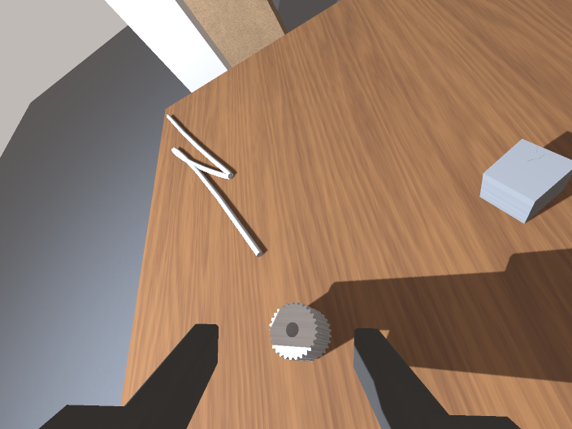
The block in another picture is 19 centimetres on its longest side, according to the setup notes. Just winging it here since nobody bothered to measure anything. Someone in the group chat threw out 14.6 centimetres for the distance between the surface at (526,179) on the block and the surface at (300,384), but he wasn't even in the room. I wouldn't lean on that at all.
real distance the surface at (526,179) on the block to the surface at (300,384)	16.4 centimetres
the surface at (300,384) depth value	17.1 centimetres
